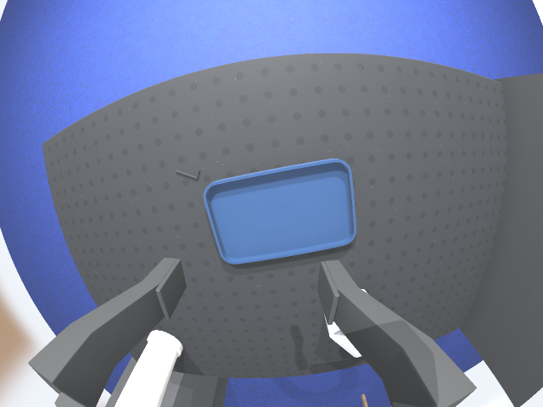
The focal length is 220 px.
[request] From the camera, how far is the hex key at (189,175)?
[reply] It's about 29.6 cm away.
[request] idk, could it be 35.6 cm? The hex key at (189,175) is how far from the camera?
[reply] Estimated at 29.6 cm.
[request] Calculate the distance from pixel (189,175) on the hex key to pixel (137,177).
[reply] That's roughly 9.6 cm.
